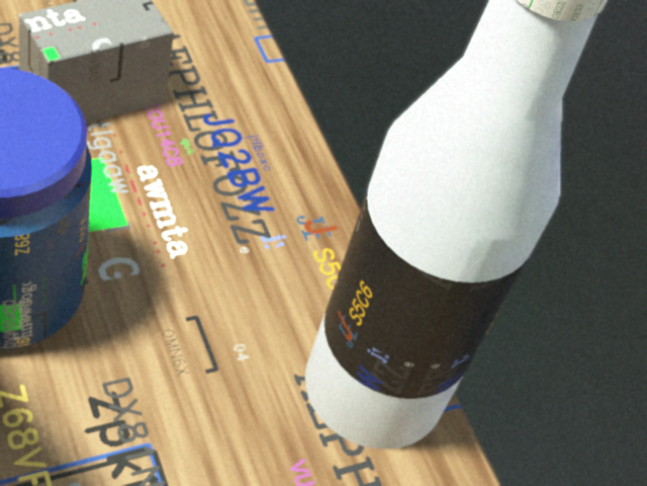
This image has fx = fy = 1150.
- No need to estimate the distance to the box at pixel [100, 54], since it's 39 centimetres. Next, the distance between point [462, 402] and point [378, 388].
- 62.6 centimetres
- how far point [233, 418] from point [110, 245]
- 7.5 centimetres
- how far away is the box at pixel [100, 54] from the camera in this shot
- 39 centimetres
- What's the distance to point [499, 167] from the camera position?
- 26.4 centimetres
